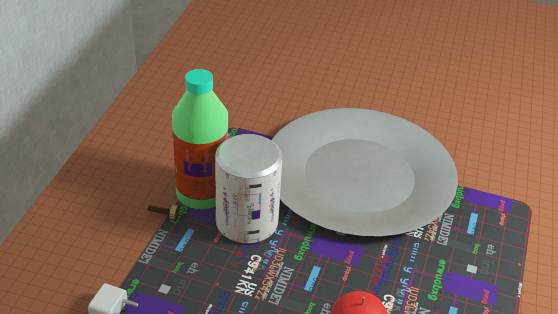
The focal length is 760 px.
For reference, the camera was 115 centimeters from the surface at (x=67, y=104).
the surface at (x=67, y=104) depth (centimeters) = 115
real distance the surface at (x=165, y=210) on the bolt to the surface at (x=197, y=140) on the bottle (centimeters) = 8
